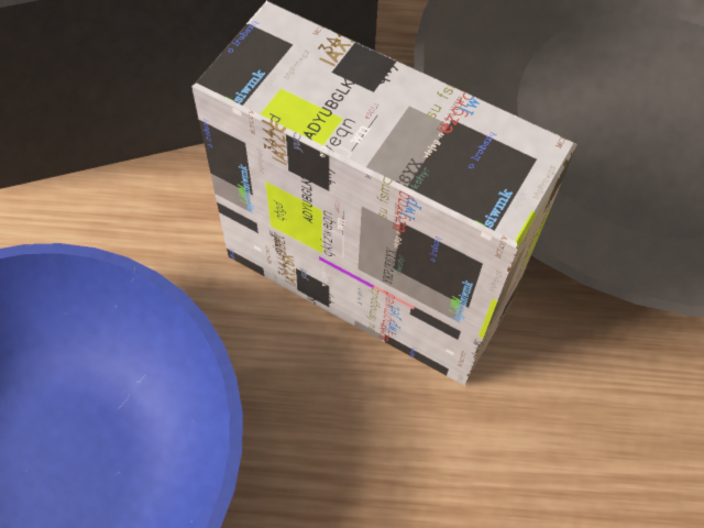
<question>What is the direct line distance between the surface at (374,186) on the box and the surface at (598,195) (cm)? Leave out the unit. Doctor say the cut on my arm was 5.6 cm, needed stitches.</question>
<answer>11</answer>
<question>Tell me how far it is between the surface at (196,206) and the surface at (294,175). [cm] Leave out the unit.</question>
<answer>7.7</answer>
